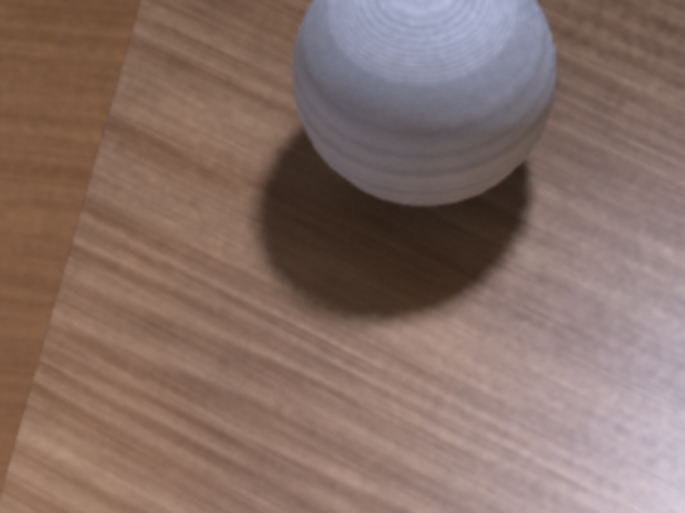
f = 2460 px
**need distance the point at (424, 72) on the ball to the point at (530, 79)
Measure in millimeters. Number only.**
24

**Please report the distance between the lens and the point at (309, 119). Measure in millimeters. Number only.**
516

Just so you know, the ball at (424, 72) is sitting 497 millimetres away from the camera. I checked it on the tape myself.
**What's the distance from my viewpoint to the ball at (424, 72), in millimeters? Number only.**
497

